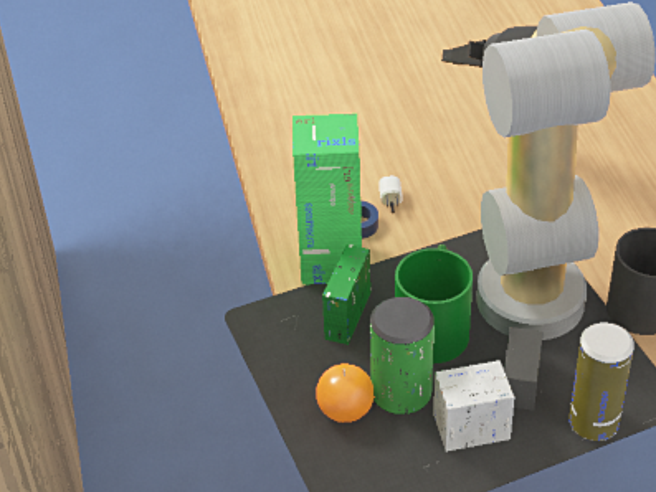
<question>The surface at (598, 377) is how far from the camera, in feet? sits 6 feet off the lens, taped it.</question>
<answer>Depth: 6 feet.</answer>
